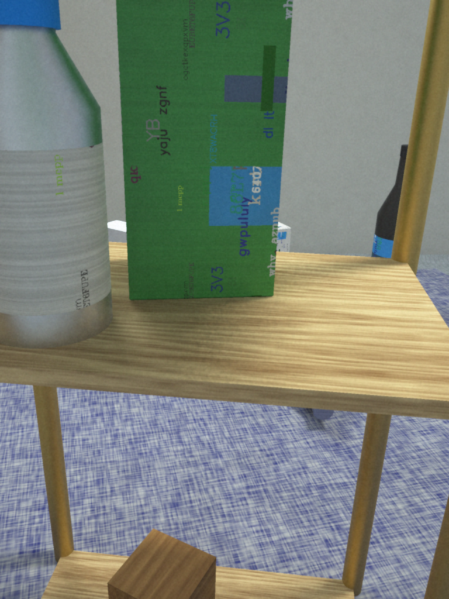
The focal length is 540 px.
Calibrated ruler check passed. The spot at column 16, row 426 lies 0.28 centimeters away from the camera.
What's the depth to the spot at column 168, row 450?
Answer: Approximately 62.6 centimeters
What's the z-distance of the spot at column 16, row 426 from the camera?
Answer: About 65.9 centimeters, going by the photo. Is 0.28 centimeters a typo?
